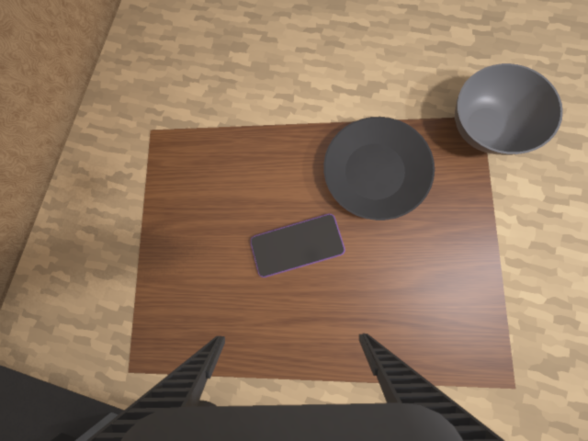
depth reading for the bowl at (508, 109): 16 inches
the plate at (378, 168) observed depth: 16 inches
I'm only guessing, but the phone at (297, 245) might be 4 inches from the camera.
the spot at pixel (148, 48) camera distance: 19 inches
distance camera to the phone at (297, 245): 15 inches
